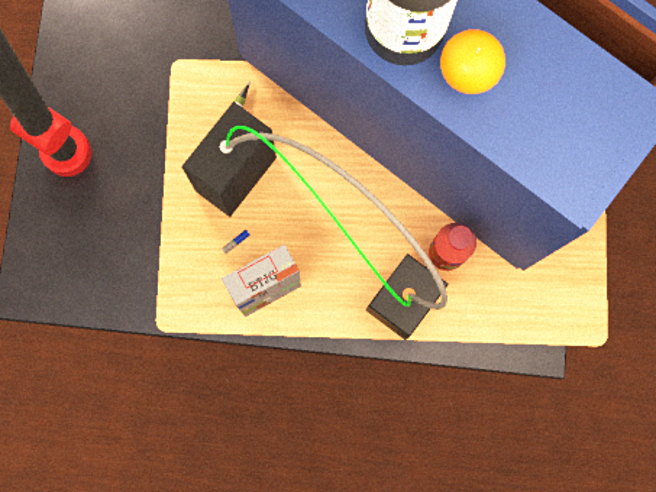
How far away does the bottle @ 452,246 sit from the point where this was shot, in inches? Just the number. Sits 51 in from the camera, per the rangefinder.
51

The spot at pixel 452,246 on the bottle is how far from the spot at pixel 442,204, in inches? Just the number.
4.6

